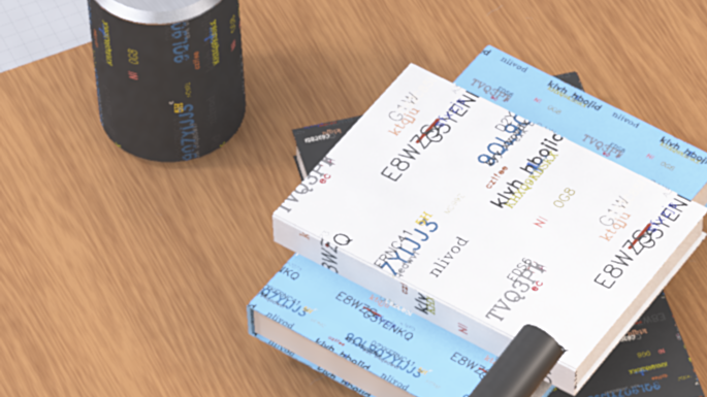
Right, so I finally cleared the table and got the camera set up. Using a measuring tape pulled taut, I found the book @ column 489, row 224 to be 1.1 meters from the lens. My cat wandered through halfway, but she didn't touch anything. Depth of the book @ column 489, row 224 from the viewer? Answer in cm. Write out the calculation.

Depth ~ 110.0 cm (from the question)
There's nothing to calculate: the depth is 110.0 cm.
